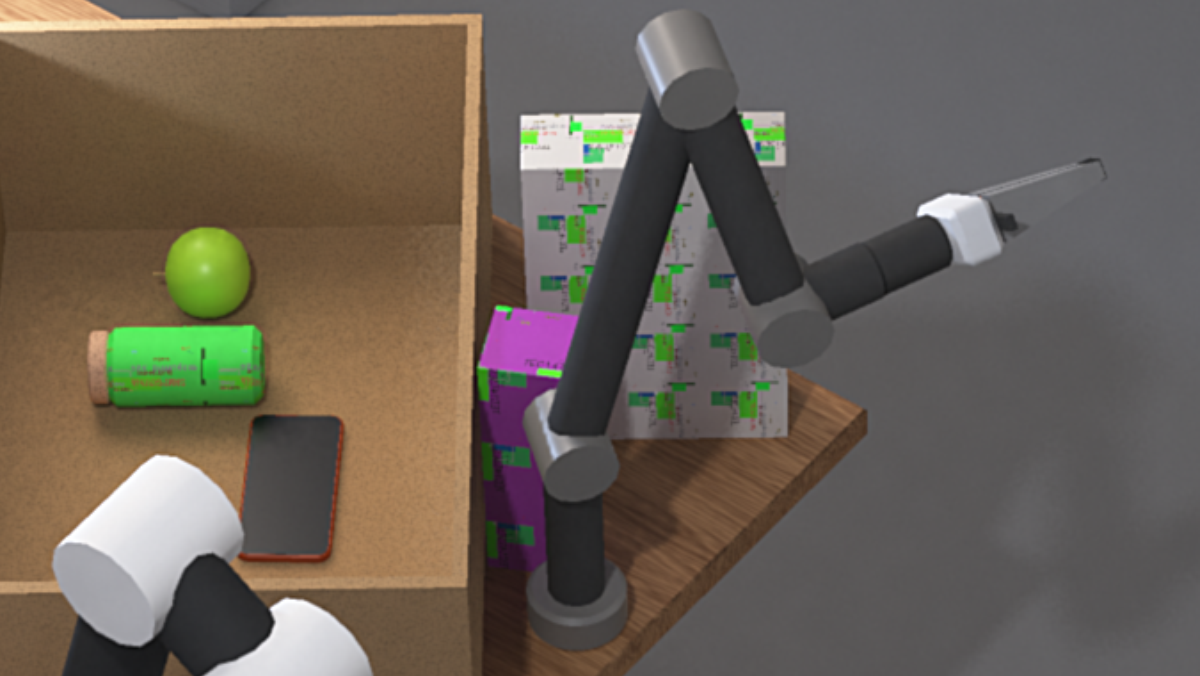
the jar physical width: 0.06 metres
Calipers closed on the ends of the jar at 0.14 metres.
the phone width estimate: 0.07 metres
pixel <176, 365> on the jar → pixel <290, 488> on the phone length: 0.14 metres
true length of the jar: 0.14 metres
